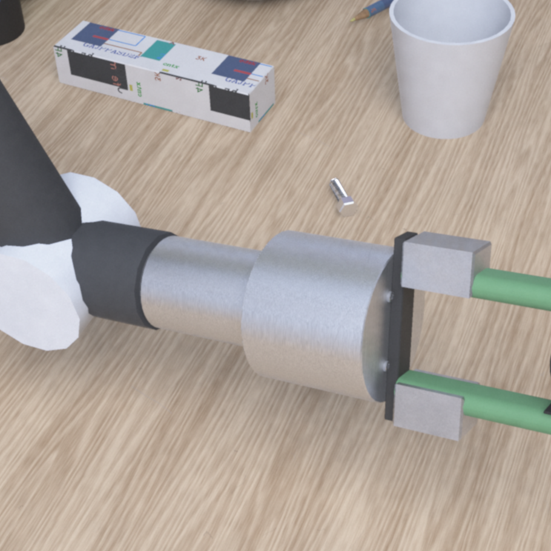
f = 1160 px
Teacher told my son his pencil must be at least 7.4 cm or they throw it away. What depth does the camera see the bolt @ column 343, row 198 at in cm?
Roughly 80.5 centimeters
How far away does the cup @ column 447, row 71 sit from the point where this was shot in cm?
Roughly 82.3 centimeters
